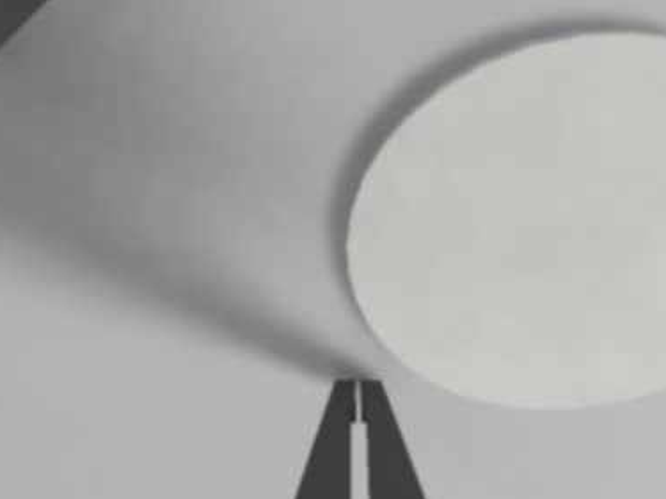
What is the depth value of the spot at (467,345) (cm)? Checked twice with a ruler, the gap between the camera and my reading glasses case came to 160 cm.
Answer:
Around 13.3 cm.
